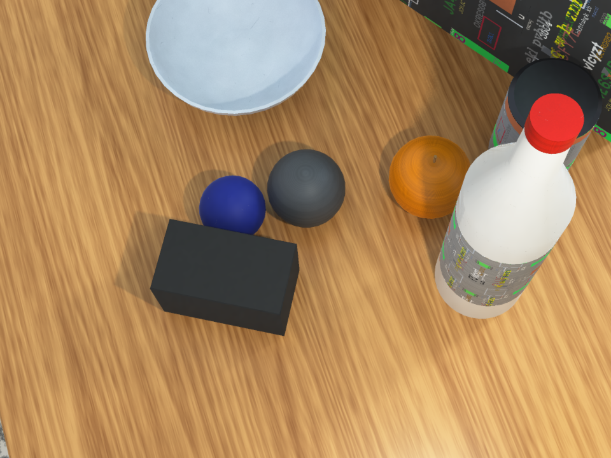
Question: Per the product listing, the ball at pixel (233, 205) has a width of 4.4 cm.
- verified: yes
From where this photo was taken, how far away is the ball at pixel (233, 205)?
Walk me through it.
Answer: True size = 4.4 cm (as stated)
Edges: (201, 196), (265, 209)
Size in the image = √((265 - 201)² + (209 - 196)²) = 65 px
Focal length ≈ 960 px
Distance = focal length × true size / size in the image = 960 × 4.4 / 65 = 65.0 cm
